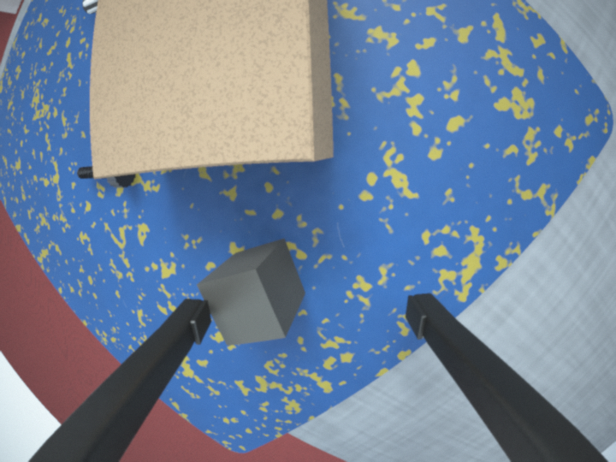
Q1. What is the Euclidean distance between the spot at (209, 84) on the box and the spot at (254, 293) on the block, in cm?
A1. 7.7

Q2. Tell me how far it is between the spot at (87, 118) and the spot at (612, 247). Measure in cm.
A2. 34.6

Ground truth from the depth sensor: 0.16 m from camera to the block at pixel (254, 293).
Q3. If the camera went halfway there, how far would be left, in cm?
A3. 8

